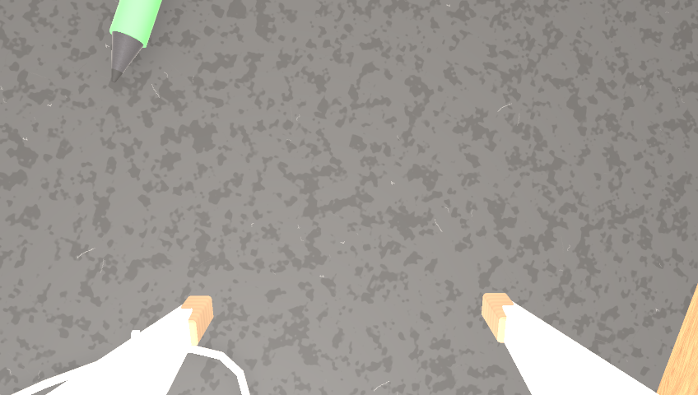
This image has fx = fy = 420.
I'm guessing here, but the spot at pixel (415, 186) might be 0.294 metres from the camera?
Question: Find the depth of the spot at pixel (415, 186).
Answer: Approximately 0.217 metres.

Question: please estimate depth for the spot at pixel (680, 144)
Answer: 0.232 metres from the camera.

